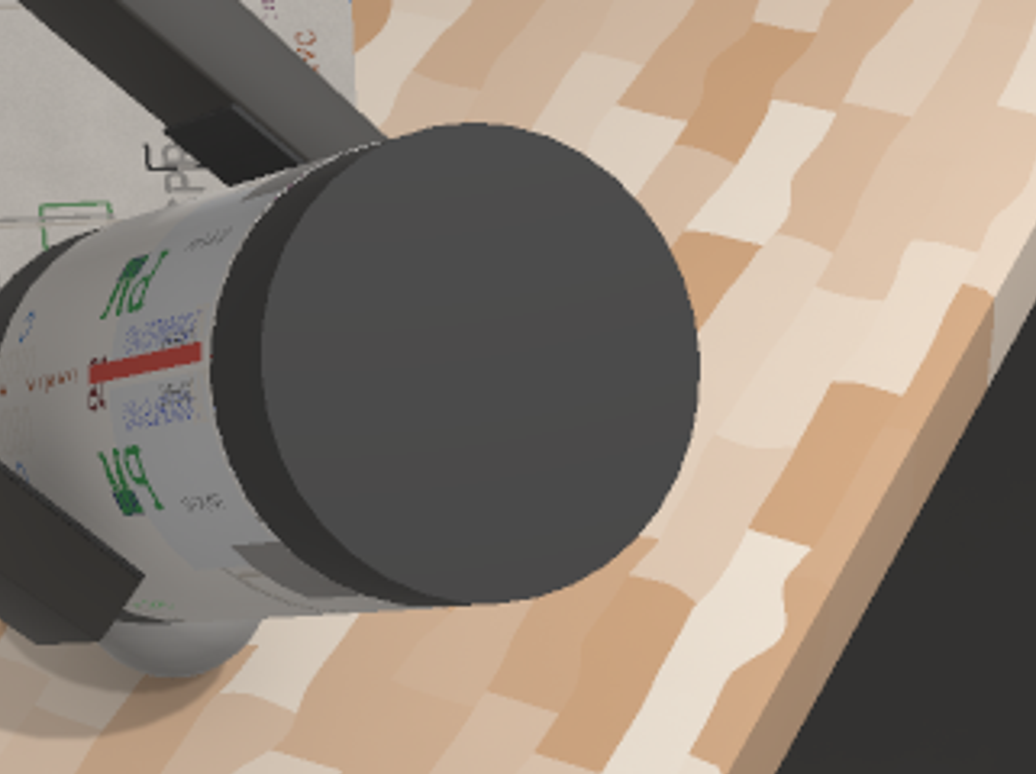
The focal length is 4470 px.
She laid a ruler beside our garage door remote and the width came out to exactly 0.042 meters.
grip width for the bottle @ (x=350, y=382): 0.049 meters
